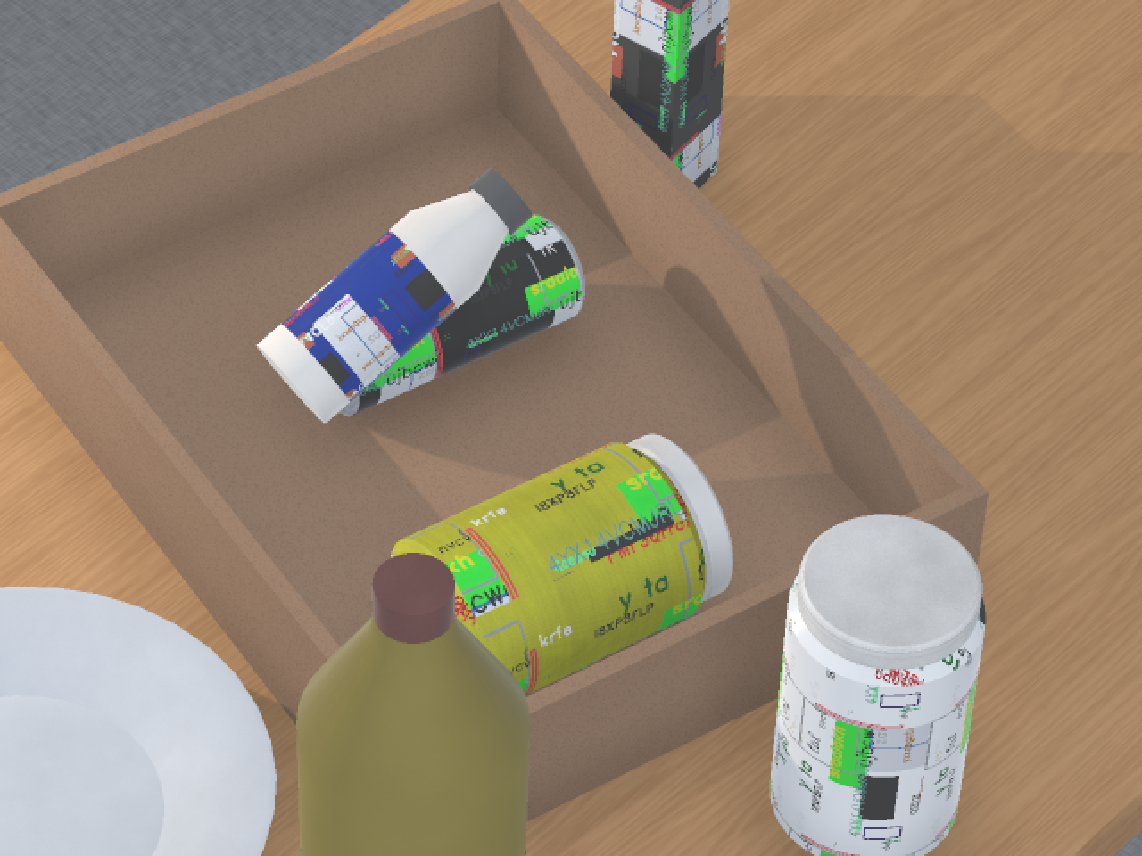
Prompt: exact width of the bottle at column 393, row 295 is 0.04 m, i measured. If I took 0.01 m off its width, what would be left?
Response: 0.03 m

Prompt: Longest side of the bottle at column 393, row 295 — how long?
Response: approx. 0.12 m

